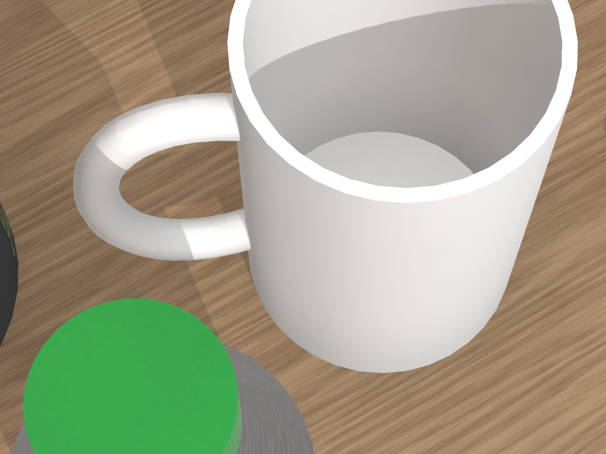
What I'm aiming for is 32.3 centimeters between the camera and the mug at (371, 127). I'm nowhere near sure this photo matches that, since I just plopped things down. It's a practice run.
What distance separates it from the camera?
approx. 40.9 centimeters

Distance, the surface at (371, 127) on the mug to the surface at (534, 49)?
approx. 8.7 centimeters

